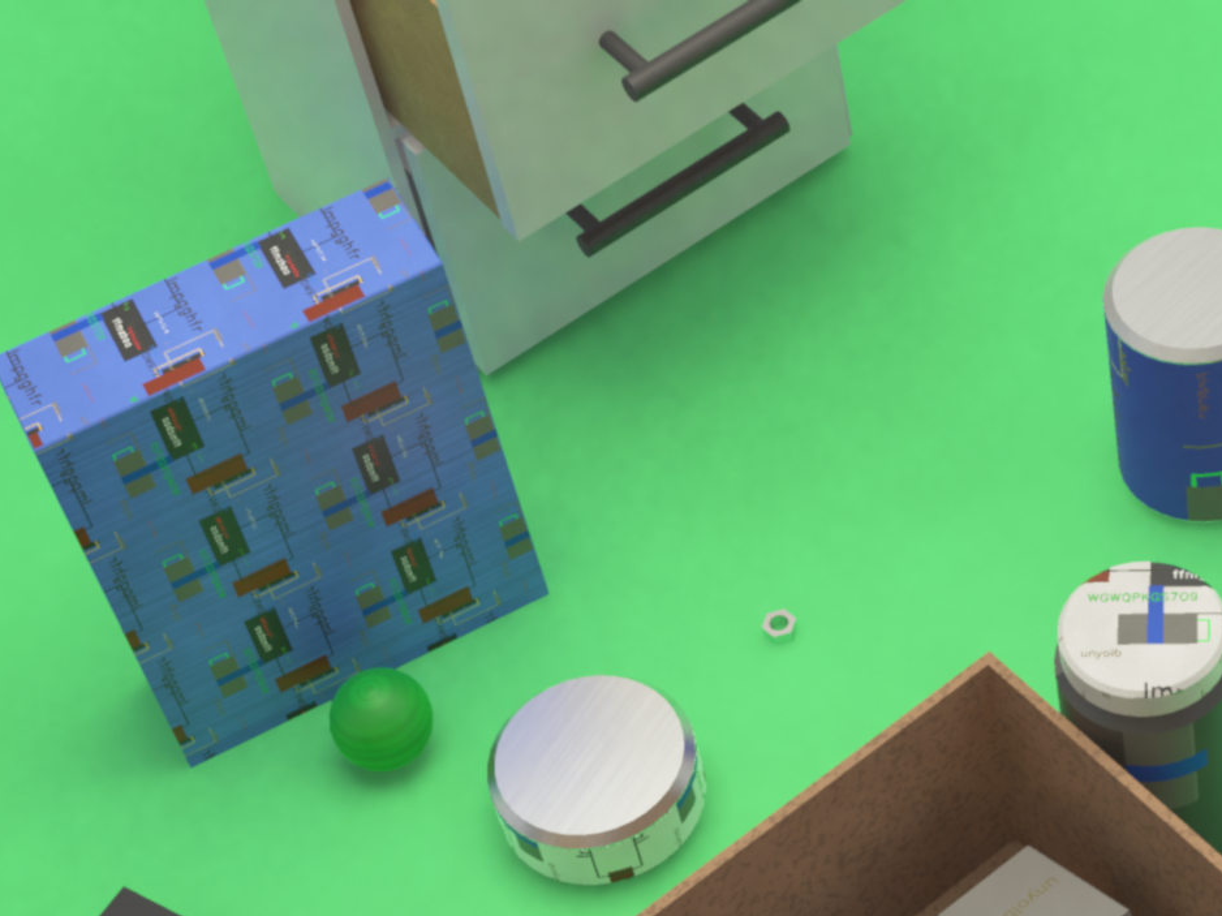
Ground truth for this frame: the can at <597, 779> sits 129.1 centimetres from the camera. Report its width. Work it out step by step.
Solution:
Distance ≈ 129.1 cm (from the question)
Opposite edges: (495, 808), (697, 751)
Size in pixels = sqrt((697 - 495)^2 + (808 - 751)^2) = 210 px
Focal length ≈ 3250 px
True size = distance * size in pixels / focal length = 129.1 * 210 / 3250 = 8.3 cm
